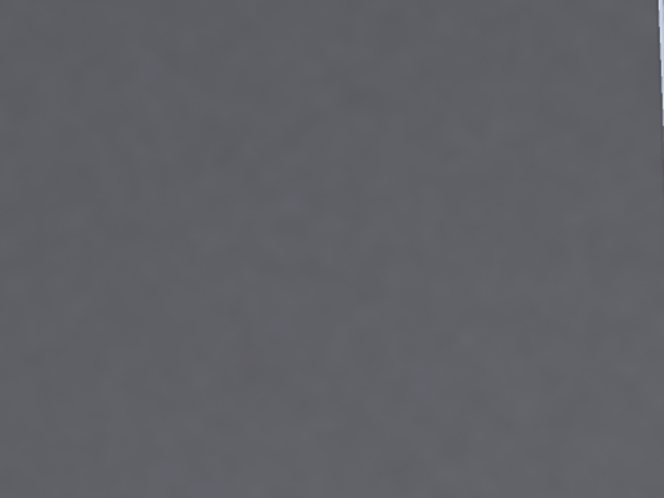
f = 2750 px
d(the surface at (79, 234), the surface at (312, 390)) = 3 inches
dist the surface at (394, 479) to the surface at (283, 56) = 5 inches
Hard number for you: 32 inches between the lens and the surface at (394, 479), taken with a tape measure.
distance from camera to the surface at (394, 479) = 32 inches
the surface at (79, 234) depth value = 33 inches
